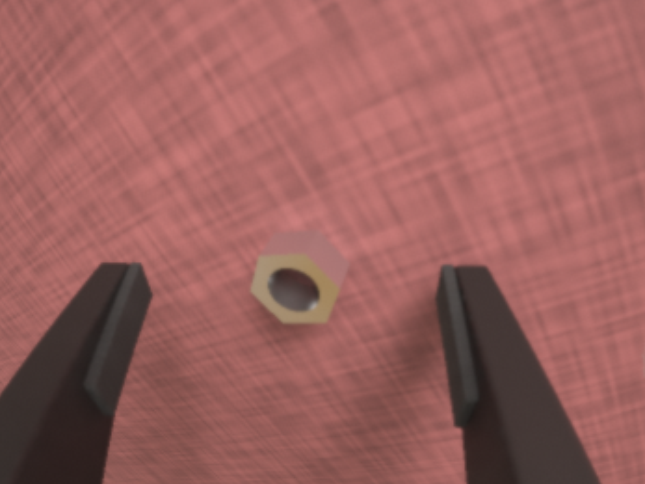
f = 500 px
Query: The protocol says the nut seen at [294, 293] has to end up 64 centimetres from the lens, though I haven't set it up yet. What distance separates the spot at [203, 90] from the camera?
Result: ~8.6 centimetres
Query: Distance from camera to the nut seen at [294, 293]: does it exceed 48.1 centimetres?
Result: no
